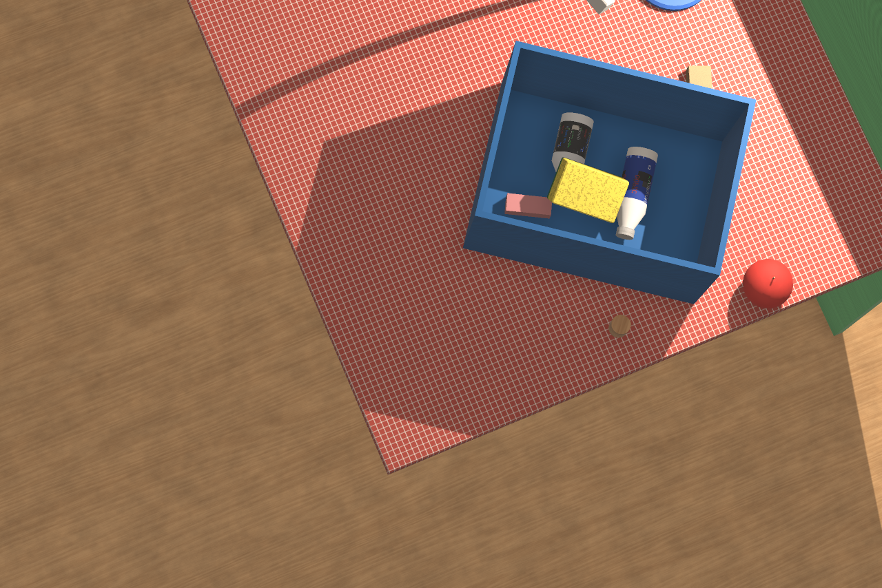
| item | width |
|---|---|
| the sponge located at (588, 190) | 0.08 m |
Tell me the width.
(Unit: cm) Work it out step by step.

True span ≈ 8.0 cm (given)
So the width is 8.0 cm.
